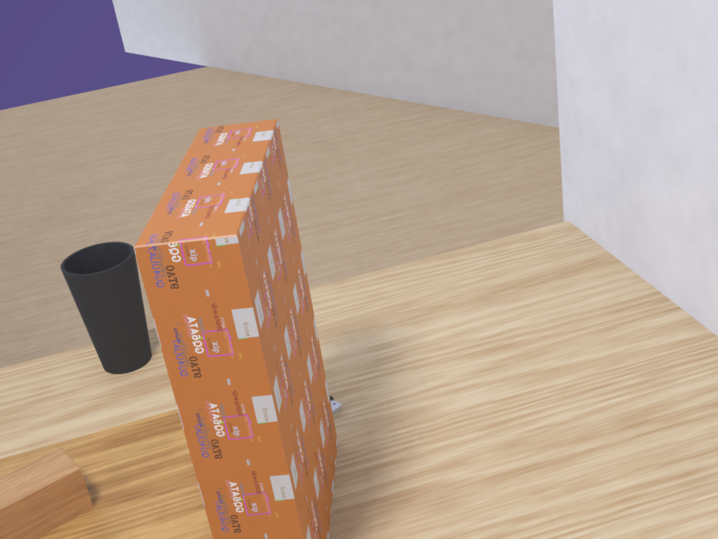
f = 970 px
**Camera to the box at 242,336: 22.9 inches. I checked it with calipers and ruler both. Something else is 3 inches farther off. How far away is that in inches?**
25.9 inches

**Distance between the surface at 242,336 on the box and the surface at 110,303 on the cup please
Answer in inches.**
17.3 inches

